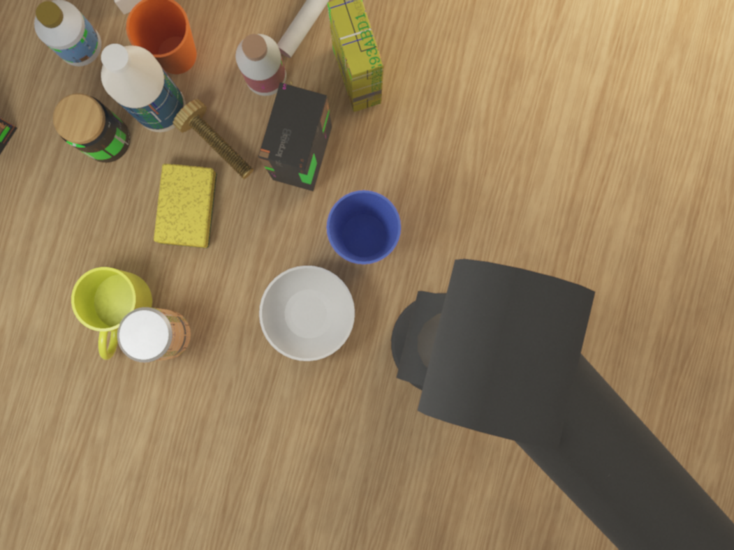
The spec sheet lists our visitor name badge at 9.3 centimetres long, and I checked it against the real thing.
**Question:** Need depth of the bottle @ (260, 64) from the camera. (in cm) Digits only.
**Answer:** 112.6

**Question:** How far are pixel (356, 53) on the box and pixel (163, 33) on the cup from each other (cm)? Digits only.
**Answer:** 31.1

